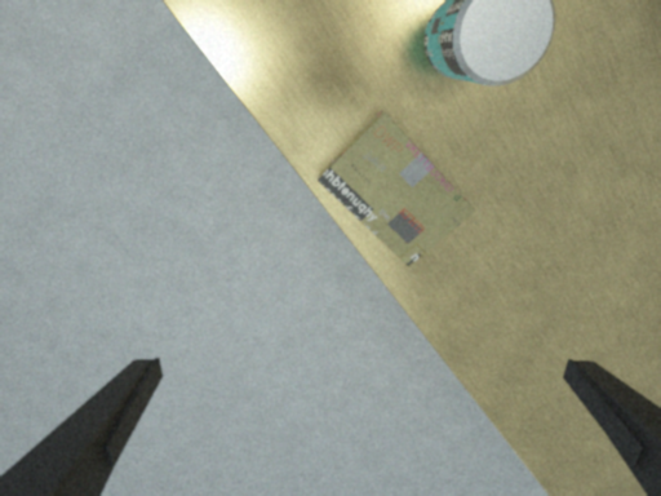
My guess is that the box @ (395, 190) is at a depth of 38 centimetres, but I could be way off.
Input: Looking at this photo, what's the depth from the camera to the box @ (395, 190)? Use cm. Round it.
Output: 43 centimetres
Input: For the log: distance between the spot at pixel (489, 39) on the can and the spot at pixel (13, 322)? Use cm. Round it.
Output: 171 centimetres
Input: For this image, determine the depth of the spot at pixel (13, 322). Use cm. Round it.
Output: 141 centimetres
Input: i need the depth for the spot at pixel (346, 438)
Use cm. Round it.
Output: 167 centimetres
